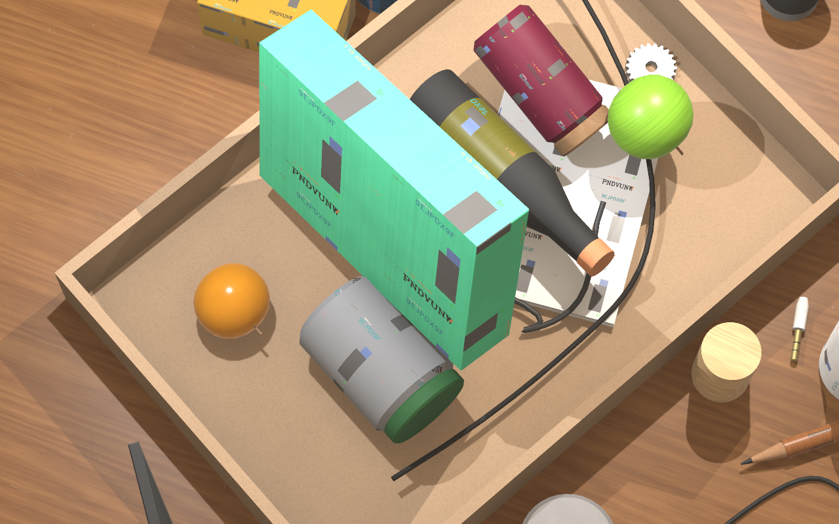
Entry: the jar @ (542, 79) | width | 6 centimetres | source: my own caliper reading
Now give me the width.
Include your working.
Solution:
Physical size ≈ 6.0 cm, as given
So the width is 6.0 cm.
